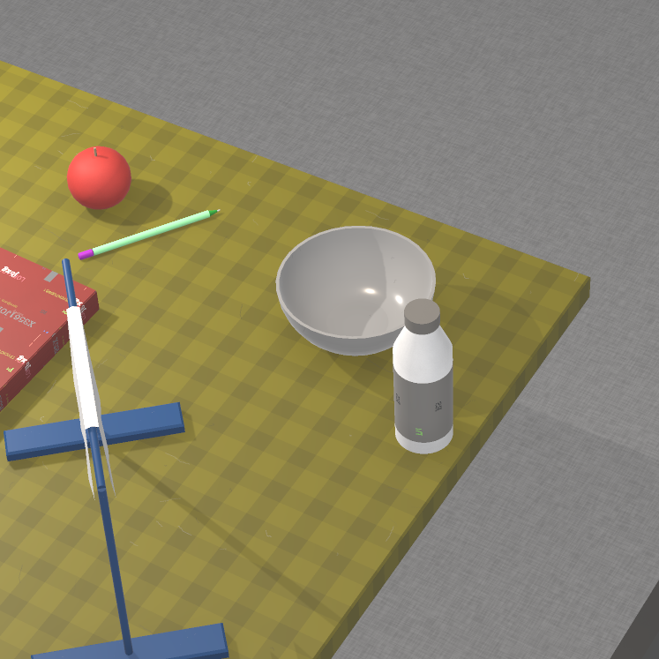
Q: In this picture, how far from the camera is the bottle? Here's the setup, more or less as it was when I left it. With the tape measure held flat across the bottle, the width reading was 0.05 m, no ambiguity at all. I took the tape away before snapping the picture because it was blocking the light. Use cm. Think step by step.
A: Physical size = 5.0 cm (as stated)
Edge pixels: (394, 376), (452, 375)
Size in pixels = sqrt((452 - 394)**2 + (376 - 375)**2) = 58 px
Focal length ~ 2370 px
Depth = focal length * physical size / size in pixels = 2370 * 5.0 / 58 = 204.3 cm
